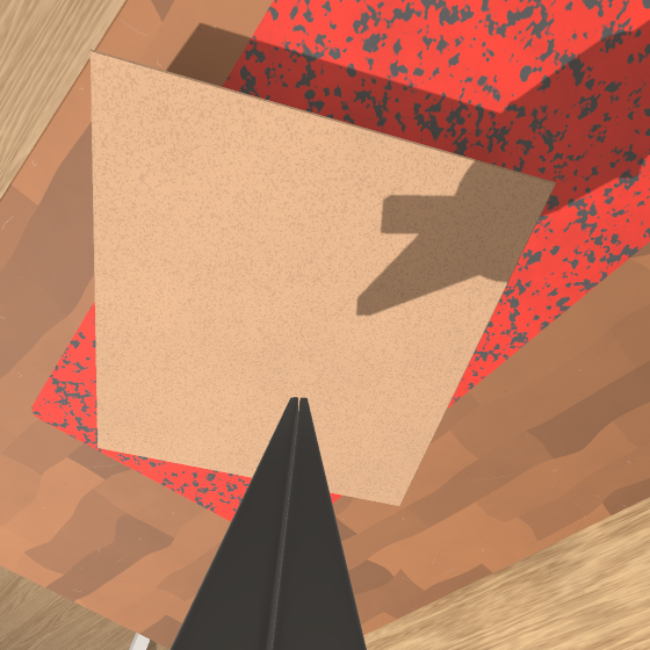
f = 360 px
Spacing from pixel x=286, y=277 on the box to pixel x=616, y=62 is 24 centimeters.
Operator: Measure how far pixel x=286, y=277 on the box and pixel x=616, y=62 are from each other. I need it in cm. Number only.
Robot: 24
